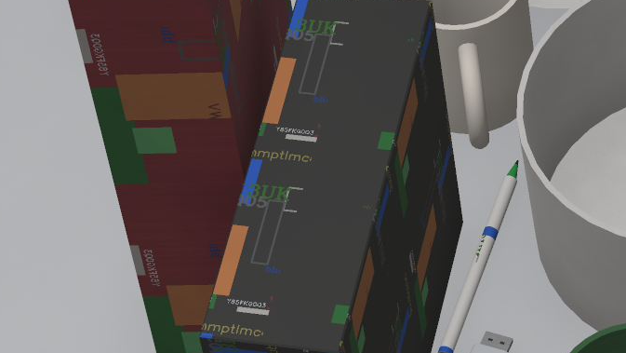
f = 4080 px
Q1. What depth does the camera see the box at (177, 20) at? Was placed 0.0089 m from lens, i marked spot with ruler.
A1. About 1.76 m, going by the photo. Is 0.0089 m a typo?

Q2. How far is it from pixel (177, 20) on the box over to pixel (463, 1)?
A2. 0.34 m

